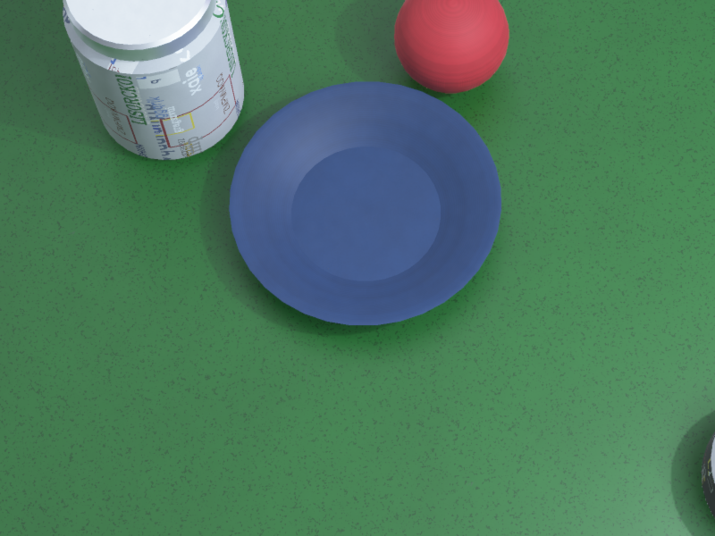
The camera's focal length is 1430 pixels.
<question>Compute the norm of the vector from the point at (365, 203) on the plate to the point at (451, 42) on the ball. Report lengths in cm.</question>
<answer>Approx. 10.4 cm.</answer>
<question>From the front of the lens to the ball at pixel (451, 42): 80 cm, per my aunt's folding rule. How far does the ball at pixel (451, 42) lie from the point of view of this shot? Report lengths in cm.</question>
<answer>80 cm.</answer>
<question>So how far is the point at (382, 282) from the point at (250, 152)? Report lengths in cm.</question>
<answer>Approx. 10.8 cm.</answer>
